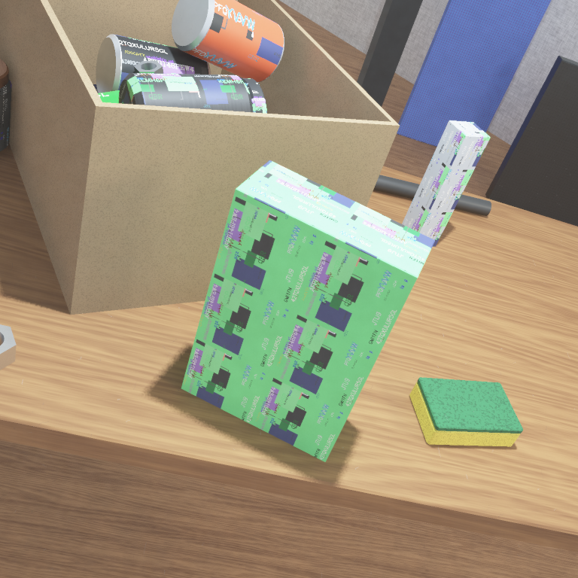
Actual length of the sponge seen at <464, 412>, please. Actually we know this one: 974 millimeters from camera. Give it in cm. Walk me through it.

Depth = 97.4 cm, as given
Edges: (416, 410), (515, 413)
Size in the image = sqrt((515 - 416)^2 + (413 - 410)^2) = 99 px
Focal length ≈ 690 px
Actual size = depth * size in the image / focal length = 97.4 * 99 / 690 = 14.0 cm
